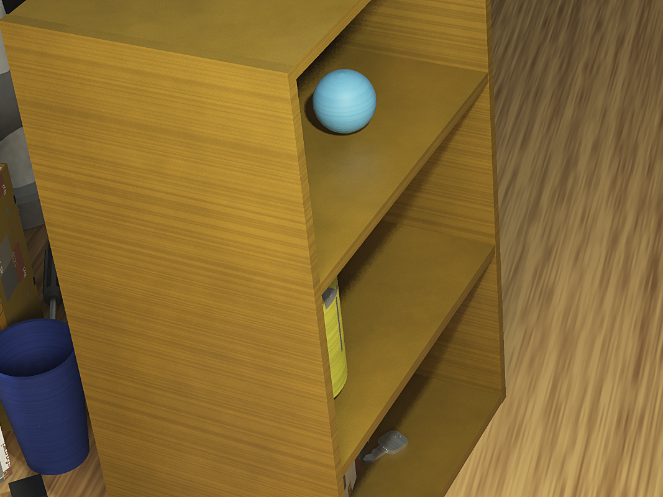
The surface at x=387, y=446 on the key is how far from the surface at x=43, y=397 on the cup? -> 24.9 centimetres
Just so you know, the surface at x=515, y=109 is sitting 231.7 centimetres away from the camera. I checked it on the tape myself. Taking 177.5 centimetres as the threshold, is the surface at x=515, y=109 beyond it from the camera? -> Yes
